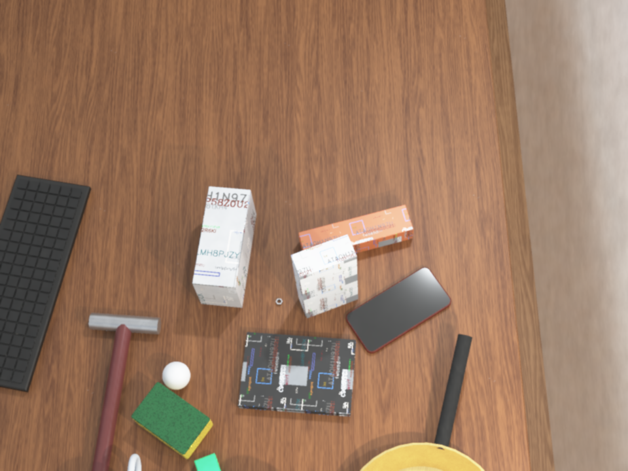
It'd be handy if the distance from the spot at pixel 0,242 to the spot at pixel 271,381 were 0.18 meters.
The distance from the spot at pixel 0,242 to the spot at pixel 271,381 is 0.51 meters.
